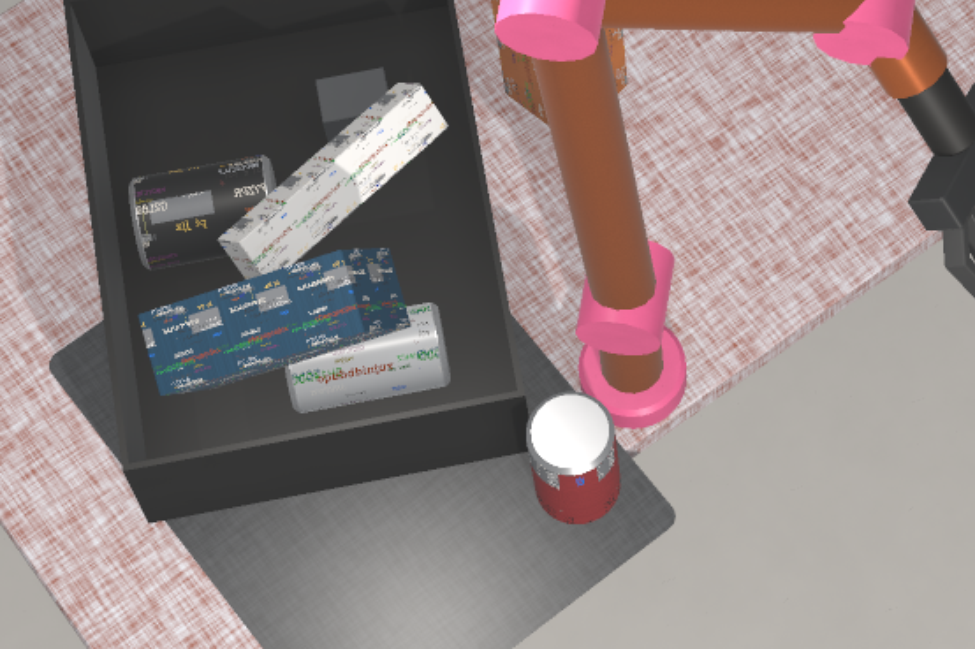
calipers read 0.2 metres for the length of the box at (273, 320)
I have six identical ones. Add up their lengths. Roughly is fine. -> 1.2 metres.
